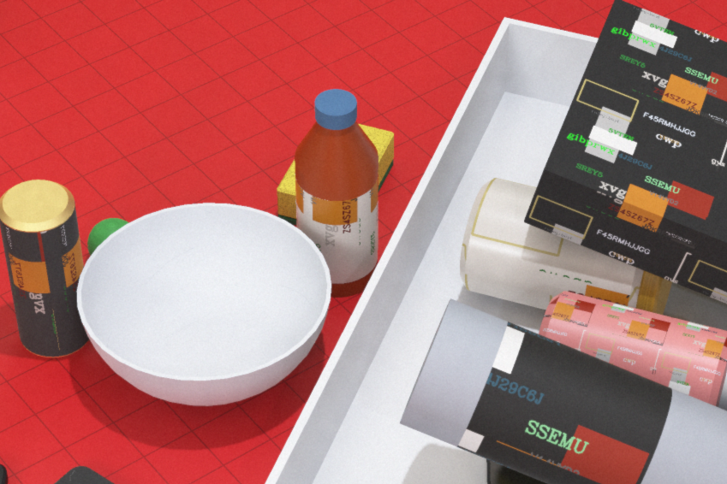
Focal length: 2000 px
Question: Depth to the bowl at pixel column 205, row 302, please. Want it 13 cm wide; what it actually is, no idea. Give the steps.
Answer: True span: about 17.8 cm
Endpoints: (77, 304), (328, 304)
Apparent span = 328 - 77 = 251 px
Depth = focal length * true span / apparent span = 2000 * 17.8 / 251 = 141.8 cm
